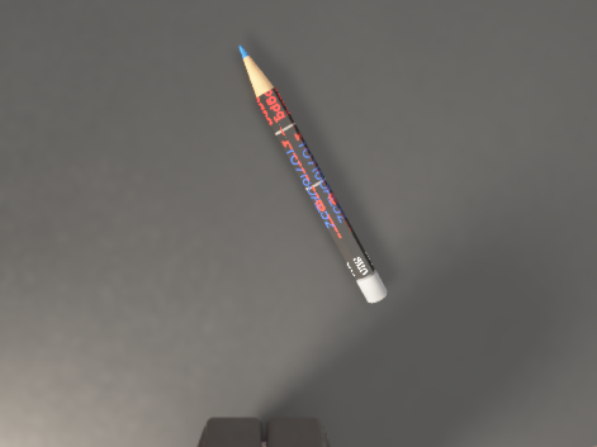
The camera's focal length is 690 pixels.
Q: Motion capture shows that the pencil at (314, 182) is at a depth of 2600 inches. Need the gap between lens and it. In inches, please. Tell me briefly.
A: 2600 inches can't be right. It looks like about 12.3 inches.
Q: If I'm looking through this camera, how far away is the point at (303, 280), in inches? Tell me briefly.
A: The camera is 12.7 inches from the point at (303, 280).
